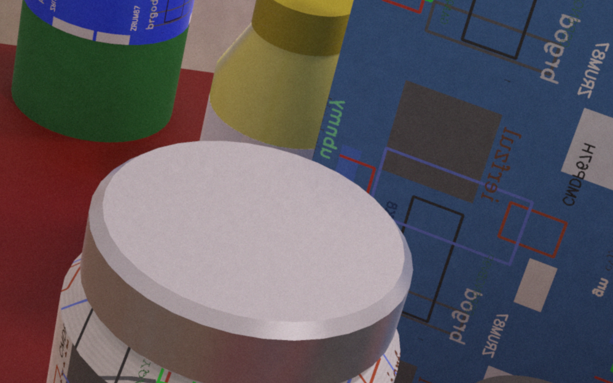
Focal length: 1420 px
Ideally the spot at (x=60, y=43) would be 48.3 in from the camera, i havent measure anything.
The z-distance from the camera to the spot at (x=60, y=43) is 19.3 in.
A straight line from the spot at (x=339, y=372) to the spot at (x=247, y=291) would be 0.8 in long.
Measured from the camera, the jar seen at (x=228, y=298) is 8.7 in away.
